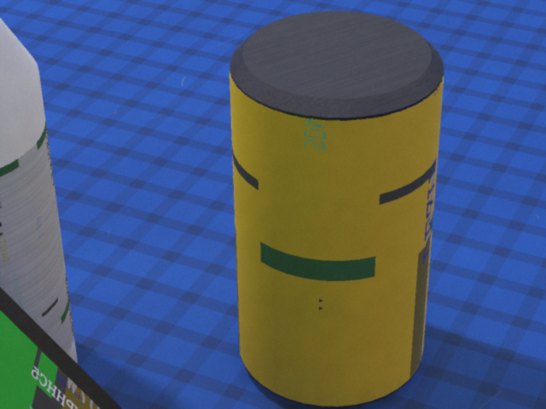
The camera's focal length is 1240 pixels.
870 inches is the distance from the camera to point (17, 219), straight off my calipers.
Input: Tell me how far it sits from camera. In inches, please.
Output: Roughly 15 inches. The 870 inches figure must have the wrong number or unit.
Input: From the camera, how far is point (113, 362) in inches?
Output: 17.6 inches
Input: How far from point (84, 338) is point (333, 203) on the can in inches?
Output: 5.2 inches
